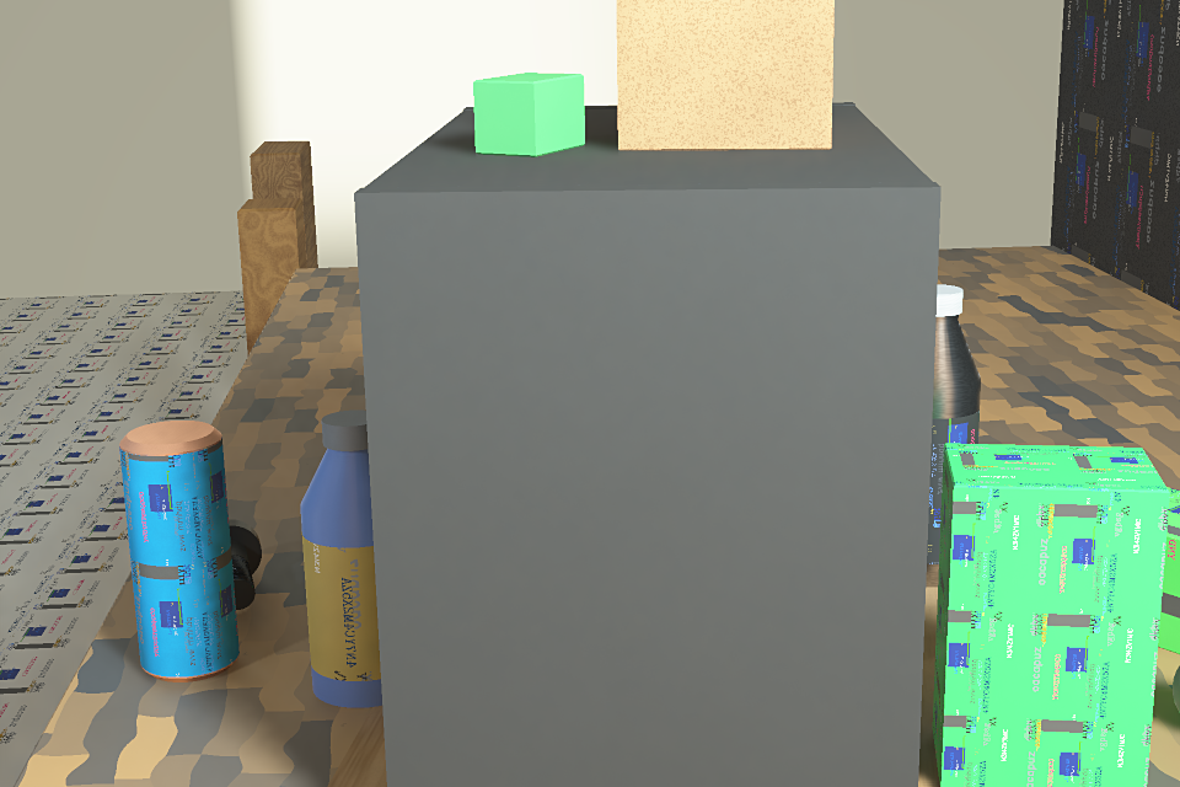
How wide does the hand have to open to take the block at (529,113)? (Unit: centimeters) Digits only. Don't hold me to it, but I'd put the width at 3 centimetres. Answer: 4
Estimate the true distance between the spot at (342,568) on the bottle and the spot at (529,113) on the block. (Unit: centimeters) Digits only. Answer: 26
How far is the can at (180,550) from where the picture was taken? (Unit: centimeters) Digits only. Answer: 87
